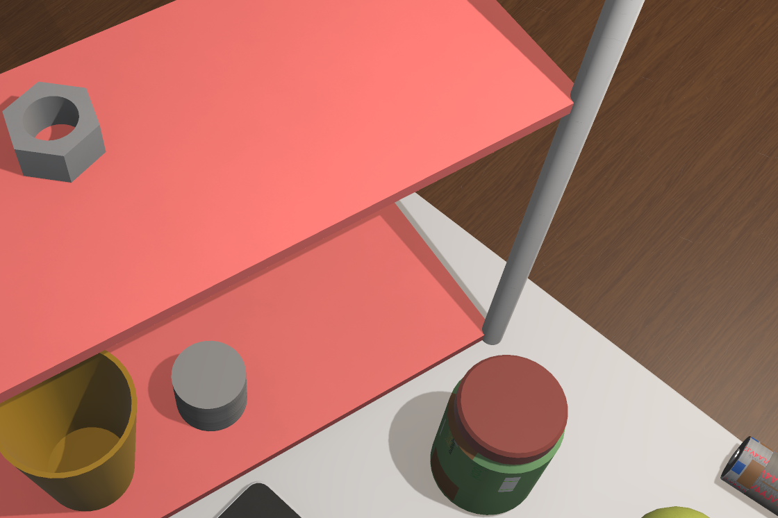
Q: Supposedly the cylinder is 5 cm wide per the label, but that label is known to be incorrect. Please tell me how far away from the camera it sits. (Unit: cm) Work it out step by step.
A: Actual size: about 4.5 cm
Edges: (173, 387), (246, 384)
Apparent size = sqrt((246 - 173)^2 + (387 - 384)^2) = 73 px
Focal length: about 1060 px
Distance = focal length * actual size / apparent size = 1060 * 4.5 / 73 = 65.3 cm
